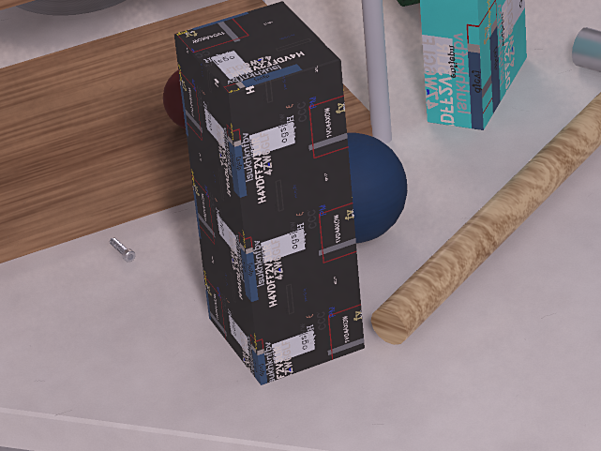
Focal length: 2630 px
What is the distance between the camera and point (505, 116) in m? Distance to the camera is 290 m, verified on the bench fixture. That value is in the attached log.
Roughly 1.73 m. The 290 m figure must have the wrong number or unit.
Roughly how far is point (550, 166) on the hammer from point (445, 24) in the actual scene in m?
roughly 0.12 m
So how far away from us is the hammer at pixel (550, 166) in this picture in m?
roughly 1.64 m
